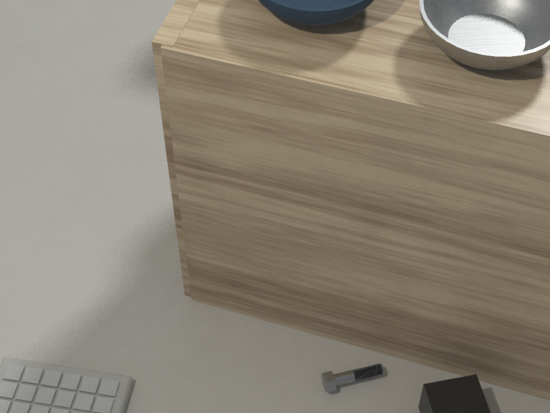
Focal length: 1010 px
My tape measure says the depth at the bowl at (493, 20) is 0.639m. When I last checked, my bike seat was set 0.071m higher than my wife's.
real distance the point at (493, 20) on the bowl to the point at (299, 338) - 0.316m
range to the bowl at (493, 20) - 0.639m
